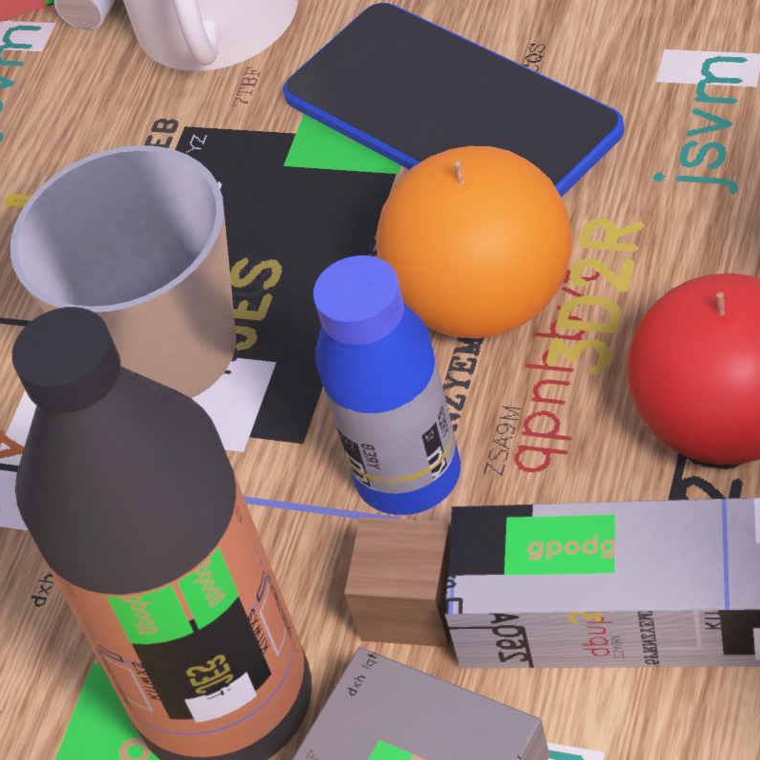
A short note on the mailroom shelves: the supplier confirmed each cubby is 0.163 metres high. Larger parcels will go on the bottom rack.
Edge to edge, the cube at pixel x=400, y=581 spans 0.035 metres.
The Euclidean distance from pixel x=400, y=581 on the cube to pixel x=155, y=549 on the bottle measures 0.135 metres.
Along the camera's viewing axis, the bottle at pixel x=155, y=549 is 0.64 metres out.
